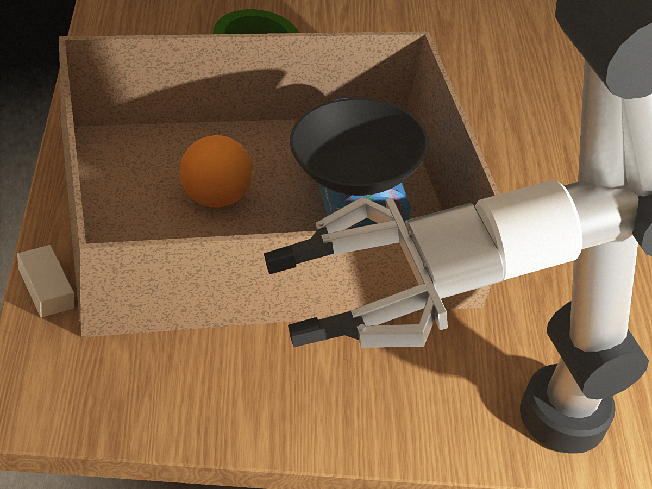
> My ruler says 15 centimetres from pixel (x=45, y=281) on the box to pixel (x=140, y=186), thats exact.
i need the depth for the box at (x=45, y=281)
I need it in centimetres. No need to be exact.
About 94 centimetres.
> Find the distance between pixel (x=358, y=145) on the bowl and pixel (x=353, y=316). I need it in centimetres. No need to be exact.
About 37 centimetres.
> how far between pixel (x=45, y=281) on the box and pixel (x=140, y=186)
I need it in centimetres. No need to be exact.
15 centimetres.
